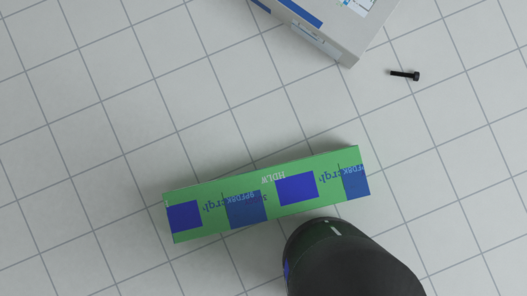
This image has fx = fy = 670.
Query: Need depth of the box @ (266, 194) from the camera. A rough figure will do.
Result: approx. 63 centimeters
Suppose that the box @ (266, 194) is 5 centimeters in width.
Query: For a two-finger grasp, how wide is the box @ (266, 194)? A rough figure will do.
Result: 5 centimeters
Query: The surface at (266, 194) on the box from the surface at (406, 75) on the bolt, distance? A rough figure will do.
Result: approx. 19 centimeters
